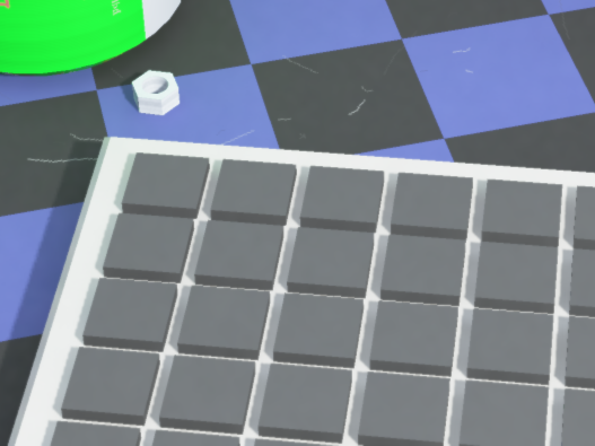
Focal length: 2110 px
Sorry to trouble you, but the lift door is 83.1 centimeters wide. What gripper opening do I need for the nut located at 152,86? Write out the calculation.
Distance ≈ 48.9 cm
Endpoints: (133, 95), (177, 90)
Size in the image = √((177 − 133)² + (95 − 90)²) = 44 px
Real size = distance × size in the image / focal length = 48.9 × 44 / 2110 = 1.0 cm
